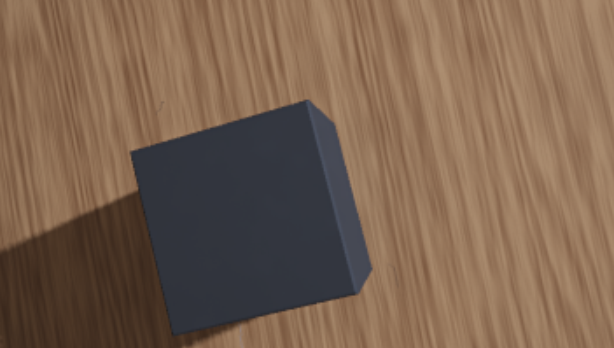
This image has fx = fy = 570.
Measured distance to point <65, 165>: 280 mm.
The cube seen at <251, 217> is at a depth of 192 mm.
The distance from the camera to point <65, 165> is 280 mm.
